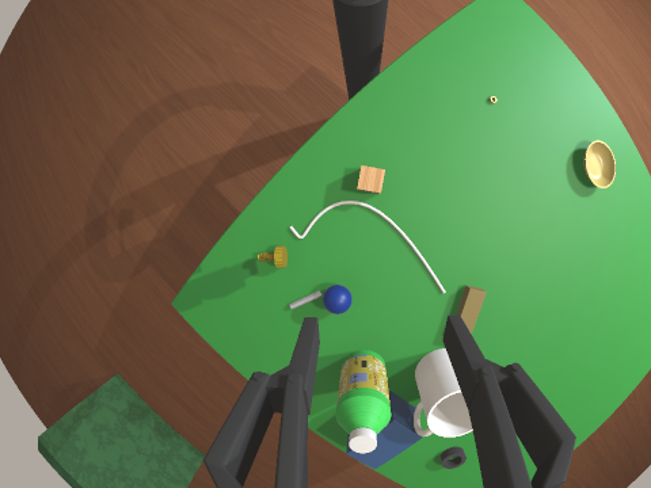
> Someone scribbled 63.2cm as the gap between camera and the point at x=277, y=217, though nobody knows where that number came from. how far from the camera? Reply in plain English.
In camera coordinates, the point at x=277, y=217 has a depth of 40.8cm.
